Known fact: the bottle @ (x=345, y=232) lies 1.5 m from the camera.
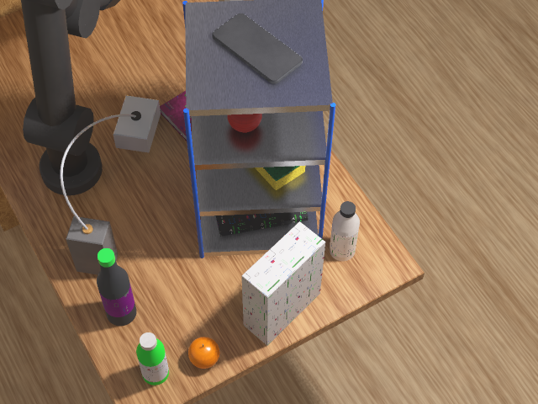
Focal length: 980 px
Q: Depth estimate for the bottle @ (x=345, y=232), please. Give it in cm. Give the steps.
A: Distance from the camera ≈ 150.0 cm, as given
Answer: 150.0 cm
